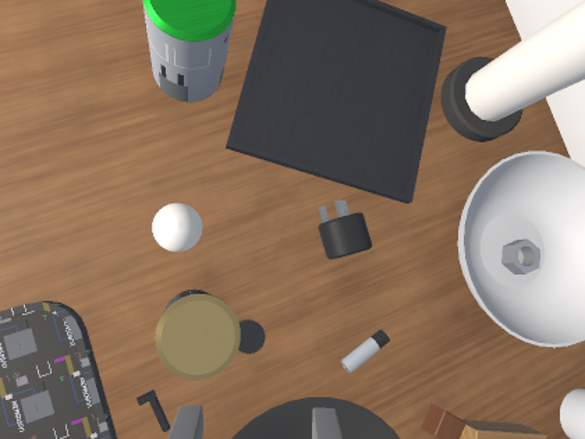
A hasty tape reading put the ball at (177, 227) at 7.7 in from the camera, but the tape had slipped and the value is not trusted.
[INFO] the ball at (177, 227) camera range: 14.7 in
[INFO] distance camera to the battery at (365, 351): 16.8 in
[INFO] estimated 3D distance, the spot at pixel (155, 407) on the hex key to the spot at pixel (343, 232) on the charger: 8.8 in
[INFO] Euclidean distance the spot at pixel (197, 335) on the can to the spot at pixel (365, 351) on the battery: 8 in
